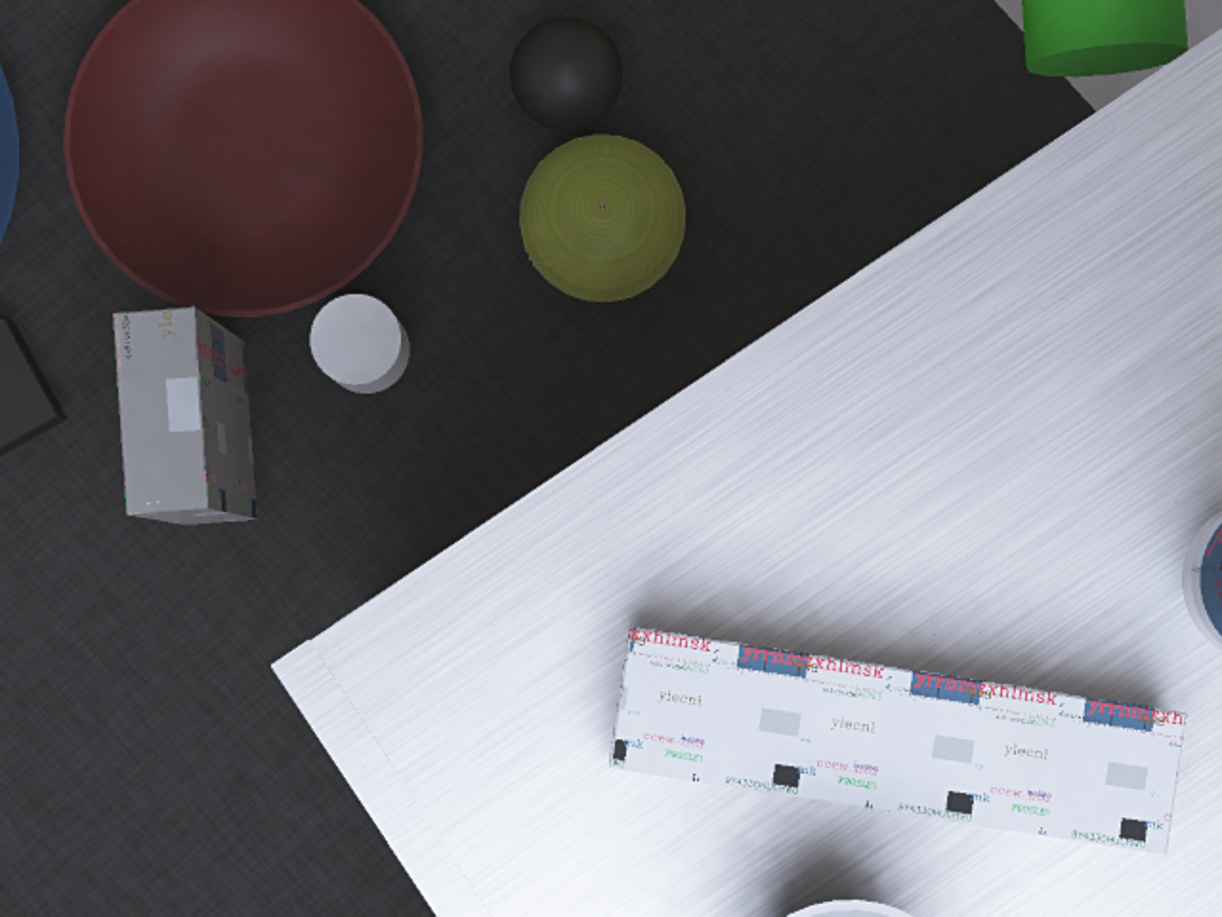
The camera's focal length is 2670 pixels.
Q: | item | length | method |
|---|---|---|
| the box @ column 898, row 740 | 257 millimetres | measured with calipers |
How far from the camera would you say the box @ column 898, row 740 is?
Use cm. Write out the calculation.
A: Actual size = 25.7 cm, as given
Edges: (618, 696), (1175, 783)
Size in pixels = sqrt((1175 - 618)^2 + (783 - 696)^2) = 564 px
Distance from the camera = focal length * actual size / size in pixels = 2670 * 25.7 / 564 = 121.7 cm
